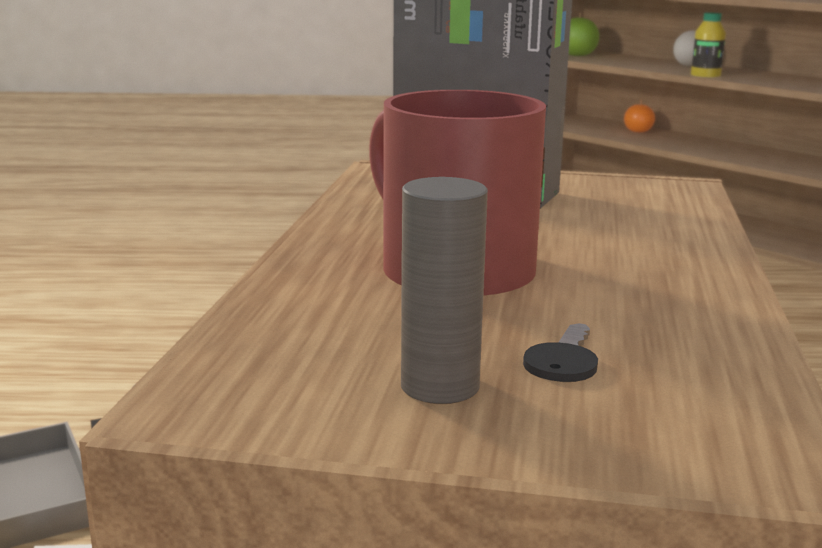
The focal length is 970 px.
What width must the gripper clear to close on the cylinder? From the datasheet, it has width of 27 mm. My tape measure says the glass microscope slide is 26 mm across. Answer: 27 mm
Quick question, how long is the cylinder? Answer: 76 mm
